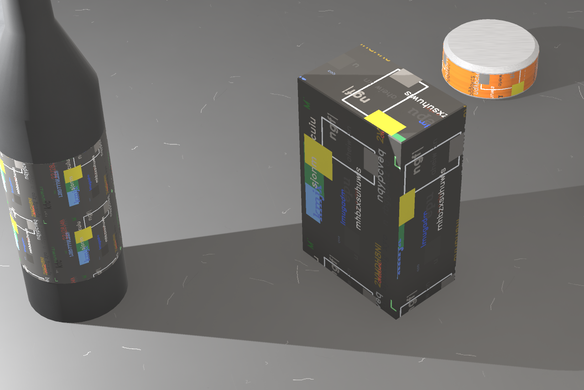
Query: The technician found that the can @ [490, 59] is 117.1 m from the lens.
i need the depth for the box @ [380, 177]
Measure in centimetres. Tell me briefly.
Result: The depth is 91 cm.
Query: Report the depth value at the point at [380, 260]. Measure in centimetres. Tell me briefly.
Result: Close to 95.8 cm.
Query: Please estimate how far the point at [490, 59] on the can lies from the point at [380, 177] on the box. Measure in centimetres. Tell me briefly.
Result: Roughly 30.3 cm.
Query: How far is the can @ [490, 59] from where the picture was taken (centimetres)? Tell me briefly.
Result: Roughly 117.1 cm. The 117.1 m figure must have the wrong number or unit.
